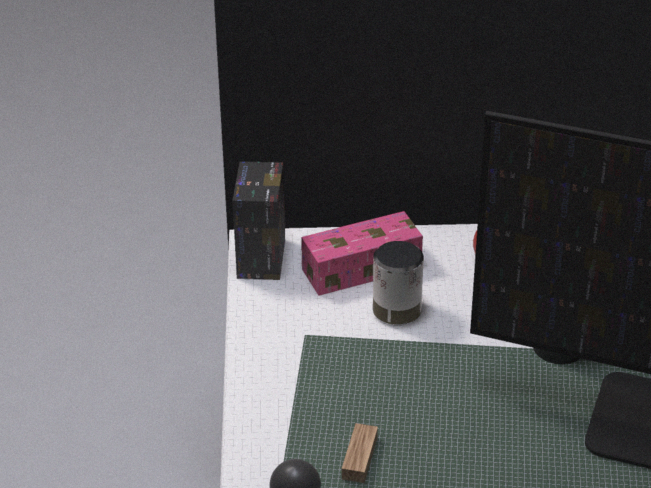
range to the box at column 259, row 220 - 7.4 feet
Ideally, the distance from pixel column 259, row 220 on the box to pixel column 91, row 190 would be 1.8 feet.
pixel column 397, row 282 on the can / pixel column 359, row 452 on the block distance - 1 foot
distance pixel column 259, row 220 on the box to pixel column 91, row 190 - 6.2 feet
